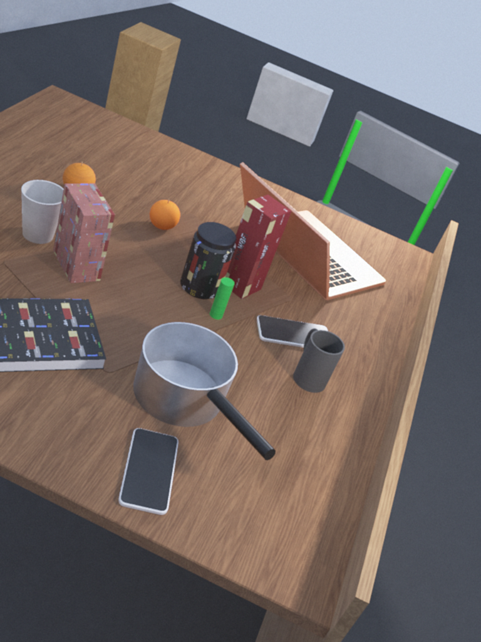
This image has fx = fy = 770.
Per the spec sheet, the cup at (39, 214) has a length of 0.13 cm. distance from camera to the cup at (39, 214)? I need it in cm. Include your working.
0.13 cm can't be right, so I'll go by the picture.
Real size ≈ 13.0 cm
Opposite edges: (33, 242), (43, 180)
Size in the image = √((43 - 33)² + (242 - 180)²) = 63 px
Depth = focal length × real size / size in the image = 770 × 13.0 / 63 = 158.9 cm
